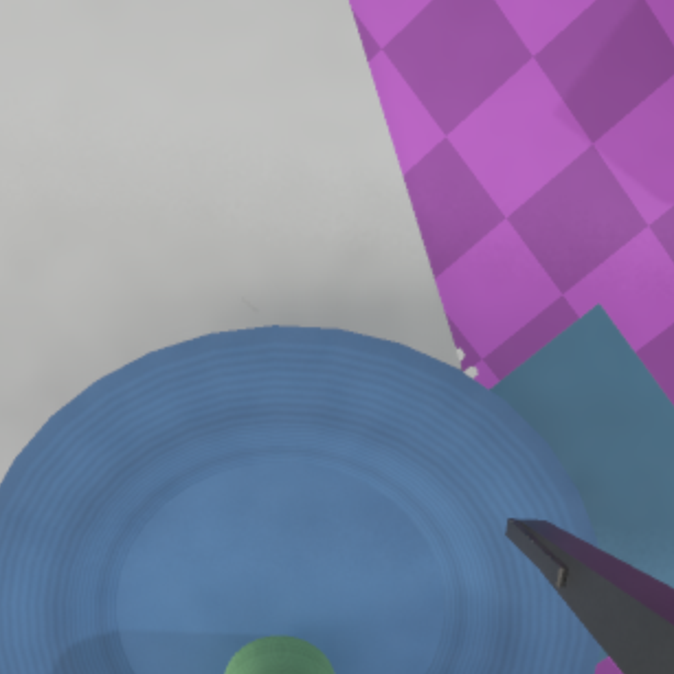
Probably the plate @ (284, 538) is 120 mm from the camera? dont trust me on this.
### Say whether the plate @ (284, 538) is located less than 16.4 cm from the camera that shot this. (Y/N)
Y

